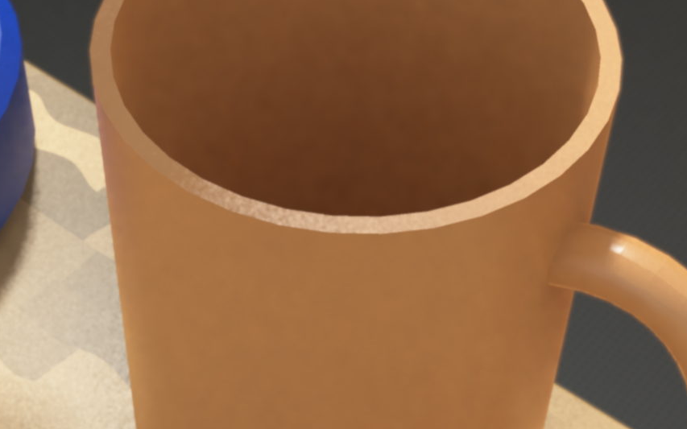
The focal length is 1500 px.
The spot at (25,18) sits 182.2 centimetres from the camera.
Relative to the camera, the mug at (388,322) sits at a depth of 21 centimetres.
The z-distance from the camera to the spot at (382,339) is 21.3 centimetres.
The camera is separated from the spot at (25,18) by 182.2 centimetres.
